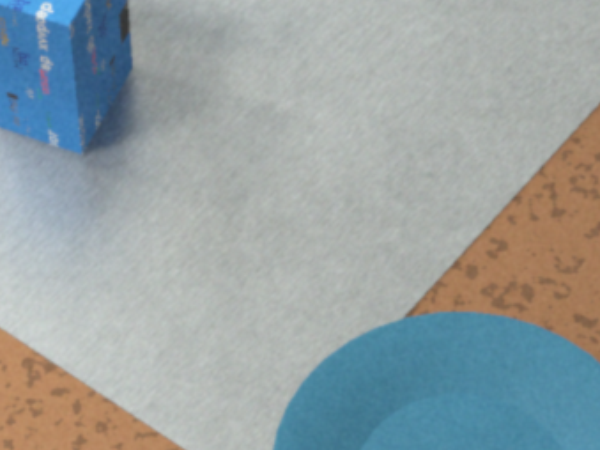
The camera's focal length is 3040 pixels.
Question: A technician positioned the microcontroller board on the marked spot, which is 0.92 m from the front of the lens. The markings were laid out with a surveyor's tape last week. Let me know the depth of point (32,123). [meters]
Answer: 1.85

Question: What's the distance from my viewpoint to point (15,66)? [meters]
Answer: 1.81

